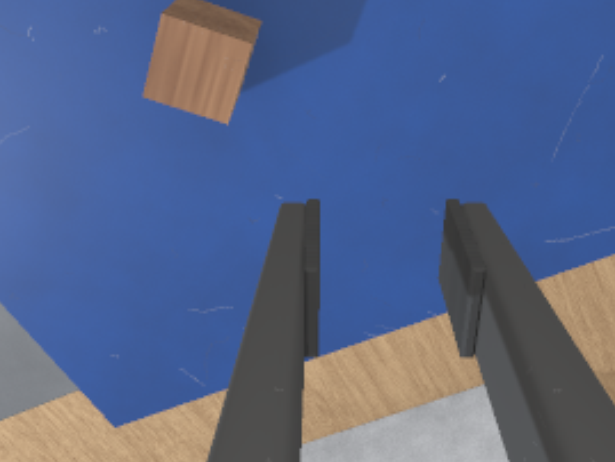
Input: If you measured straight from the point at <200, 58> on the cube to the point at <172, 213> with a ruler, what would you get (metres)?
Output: 0.087 metres
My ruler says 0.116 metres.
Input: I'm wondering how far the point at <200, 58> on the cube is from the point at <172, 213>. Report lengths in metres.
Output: 0.116 metres
